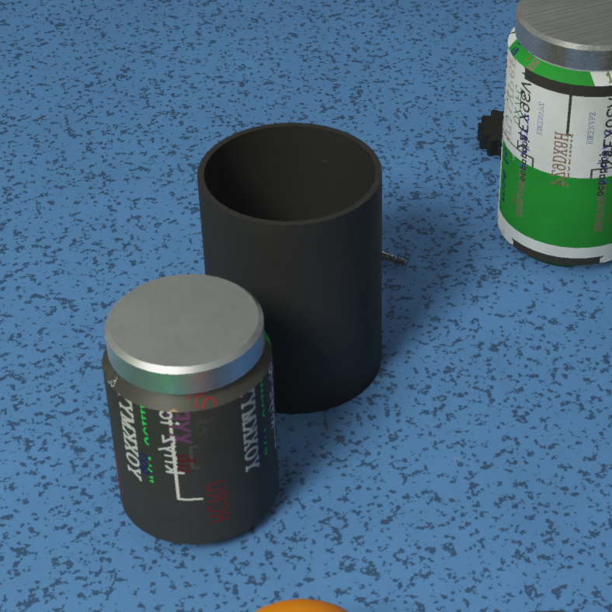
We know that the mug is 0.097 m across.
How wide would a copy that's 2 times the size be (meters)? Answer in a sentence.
That comes to 0.194 m.
